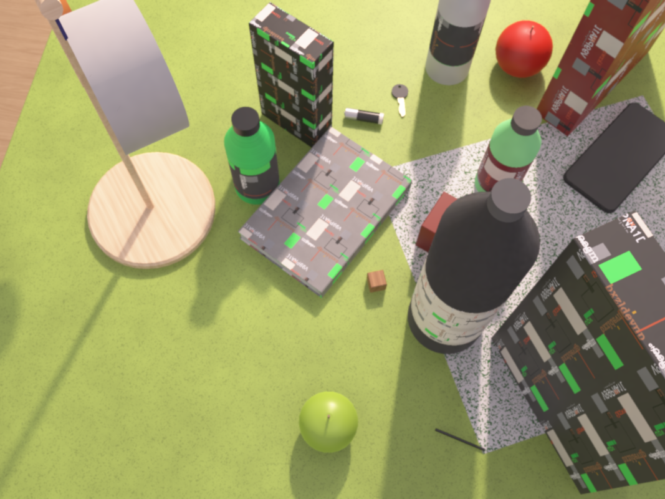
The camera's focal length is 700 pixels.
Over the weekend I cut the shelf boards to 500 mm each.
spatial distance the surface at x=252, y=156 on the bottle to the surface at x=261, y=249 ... 120 mm
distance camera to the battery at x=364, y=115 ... 908 mm
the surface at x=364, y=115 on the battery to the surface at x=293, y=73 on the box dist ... 153 mm
